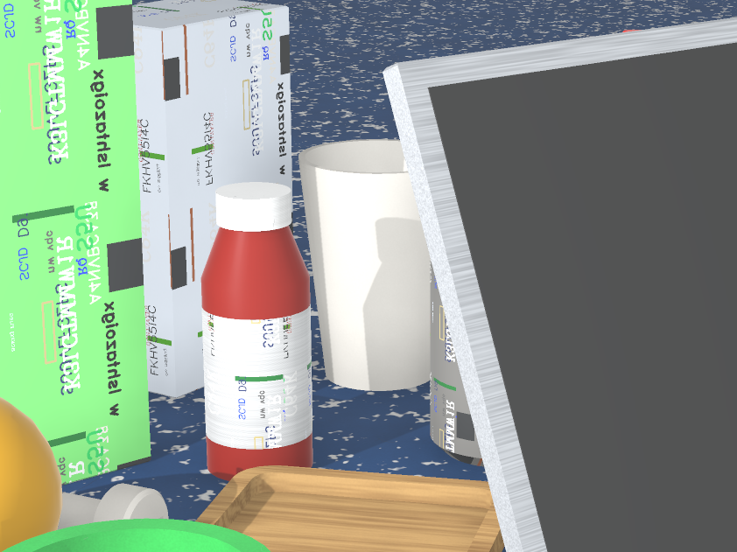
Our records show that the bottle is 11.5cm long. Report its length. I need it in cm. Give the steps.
Physical size ≈ 11.5 cm (your figure)
There's nothing to calculate: the length is 11.5 cm.
